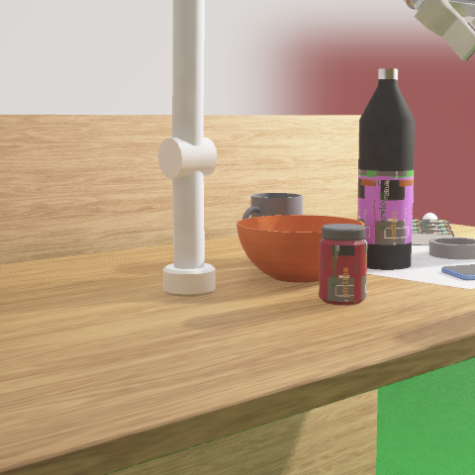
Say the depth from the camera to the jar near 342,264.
approx. 42 inches
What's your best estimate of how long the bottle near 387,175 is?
approx. 12 inches
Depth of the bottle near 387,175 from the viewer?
approx. 51 inches
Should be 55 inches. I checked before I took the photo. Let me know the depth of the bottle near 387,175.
55 inches
